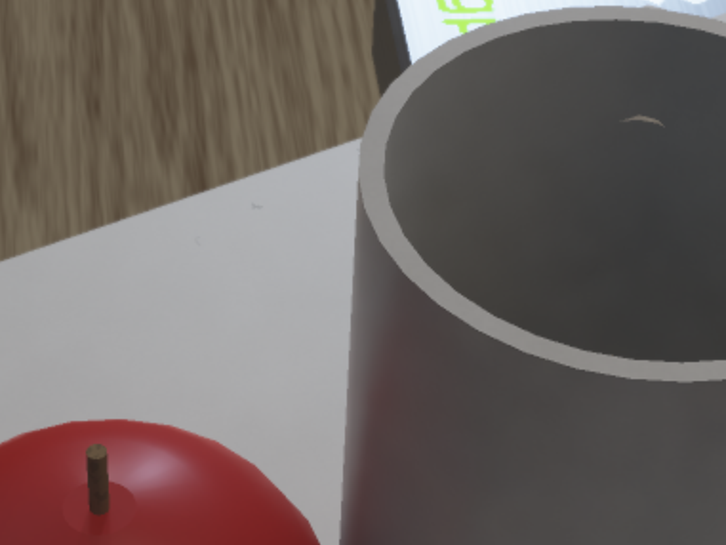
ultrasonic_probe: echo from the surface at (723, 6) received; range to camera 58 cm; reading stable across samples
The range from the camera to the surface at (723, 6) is 58 cm.
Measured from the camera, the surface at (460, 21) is 57 cm away.
